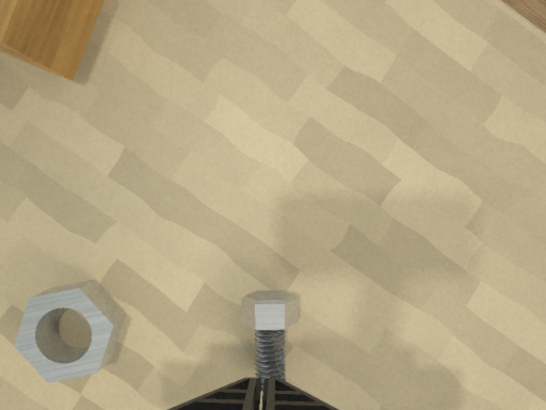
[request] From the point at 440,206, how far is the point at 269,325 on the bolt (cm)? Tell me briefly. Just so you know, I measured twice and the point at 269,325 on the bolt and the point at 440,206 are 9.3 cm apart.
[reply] It comes to 9.3 cm.
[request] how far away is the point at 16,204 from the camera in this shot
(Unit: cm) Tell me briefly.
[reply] The camera is 21.3 cm from the point at 16,204.
